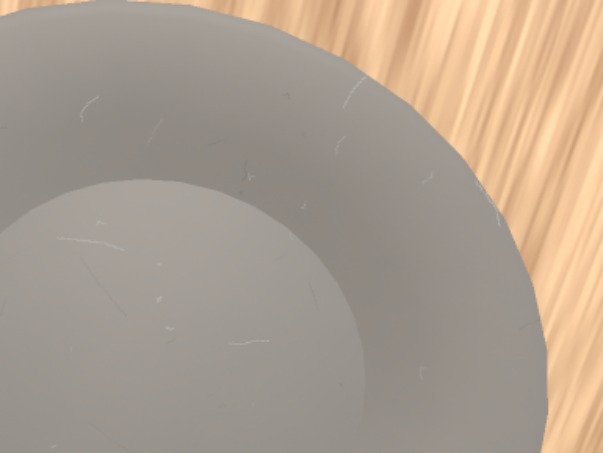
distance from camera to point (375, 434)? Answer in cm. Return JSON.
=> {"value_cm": 18.8}
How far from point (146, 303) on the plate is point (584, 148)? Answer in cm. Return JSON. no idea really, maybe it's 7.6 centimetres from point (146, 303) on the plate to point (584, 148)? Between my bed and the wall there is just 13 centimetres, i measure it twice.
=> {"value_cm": 12.1}
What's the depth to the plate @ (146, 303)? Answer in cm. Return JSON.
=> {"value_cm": 17.8}
